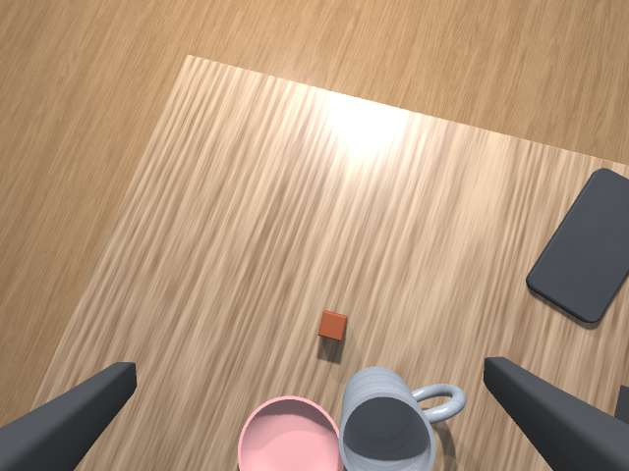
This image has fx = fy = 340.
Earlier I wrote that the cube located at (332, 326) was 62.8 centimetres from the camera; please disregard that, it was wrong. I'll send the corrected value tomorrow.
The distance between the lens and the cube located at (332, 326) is 32.1 centimetres.
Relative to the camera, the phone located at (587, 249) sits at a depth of 32.2 centimetres.
